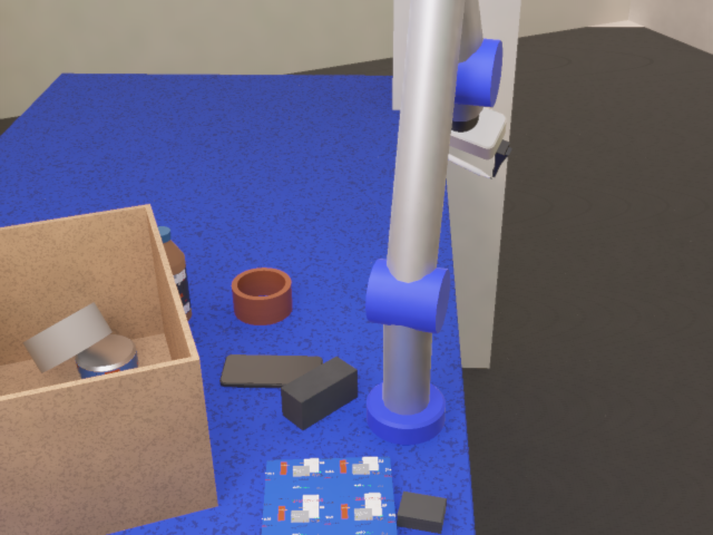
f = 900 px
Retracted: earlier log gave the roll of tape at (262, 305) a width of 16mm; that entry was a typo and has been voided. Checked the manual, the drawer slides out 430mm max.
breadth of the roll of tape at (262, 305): 89mm
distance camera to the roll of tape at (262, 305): 1368mm
